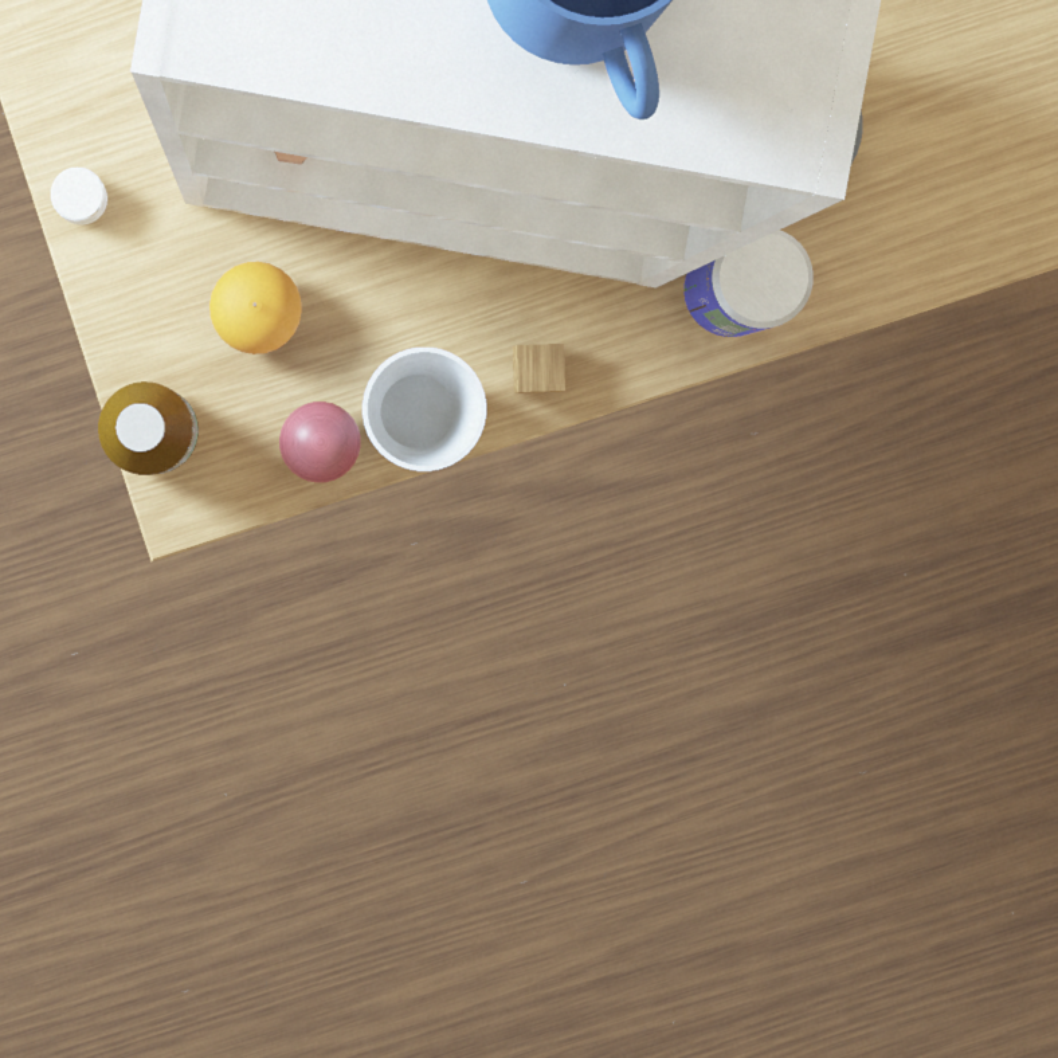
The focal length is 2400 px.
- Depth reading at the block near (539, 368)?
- 165.9 cm
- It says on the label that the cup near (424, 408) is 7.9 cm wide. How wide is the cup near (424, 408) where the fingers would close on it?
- 7.9 cm
